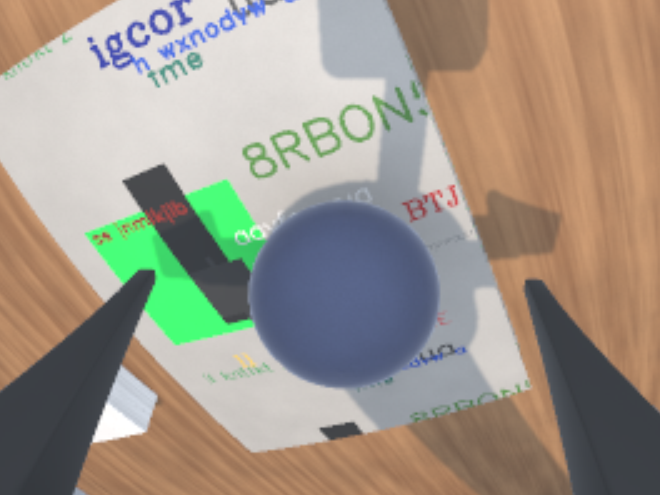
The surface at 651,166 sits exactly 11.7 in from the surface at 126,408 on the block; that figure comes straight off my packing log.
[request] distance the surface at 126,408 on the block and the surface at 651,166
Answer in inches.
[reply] 11.7 in
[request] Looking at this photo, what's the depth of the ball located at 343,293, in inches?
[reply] 5.4 in
